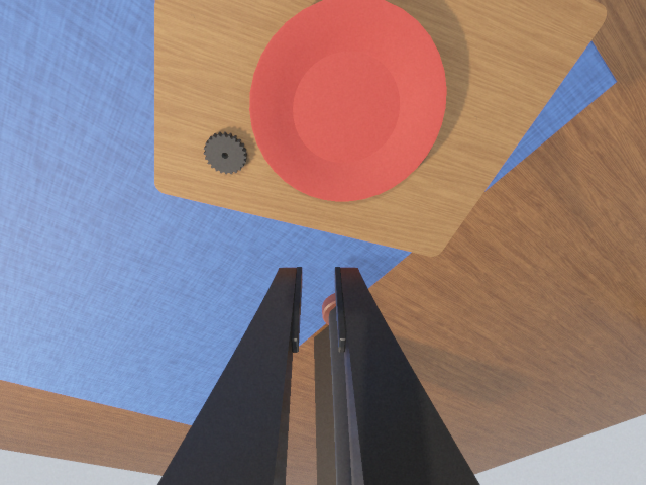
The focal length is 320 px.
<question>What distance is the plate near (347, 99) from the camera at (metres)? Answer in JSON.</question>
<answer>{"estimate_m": 0.375}</answer>
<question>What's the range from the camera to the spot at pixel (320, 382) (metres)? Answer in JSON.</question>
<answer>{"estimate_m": 1.872}</answer>
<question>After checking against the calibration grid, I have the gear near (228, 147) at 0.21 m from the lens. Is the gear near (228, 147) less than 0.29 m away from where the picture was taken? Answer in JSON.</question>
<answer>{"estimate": true}</answer>
